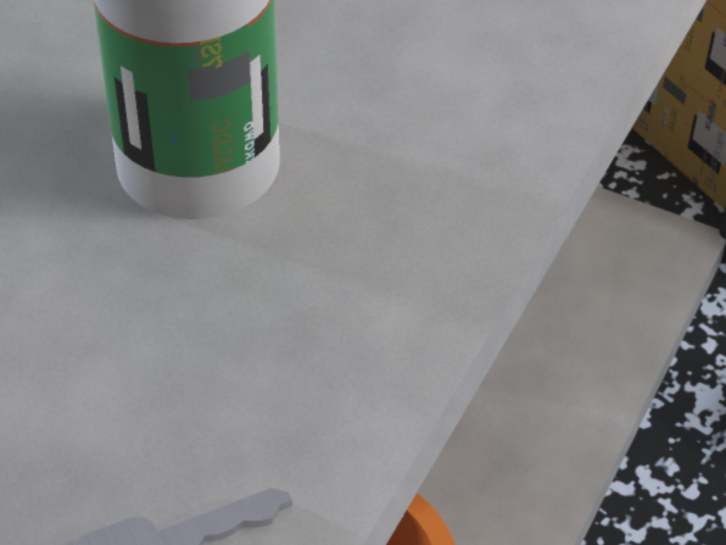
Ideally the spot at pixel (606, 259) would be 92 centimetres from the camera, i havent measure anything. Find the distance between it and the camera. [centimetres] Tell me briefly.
78.1 cm or so.

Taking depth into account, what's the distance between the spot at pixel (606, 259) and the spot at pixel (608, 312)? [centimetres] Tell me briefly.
About 3.3 cm apart.

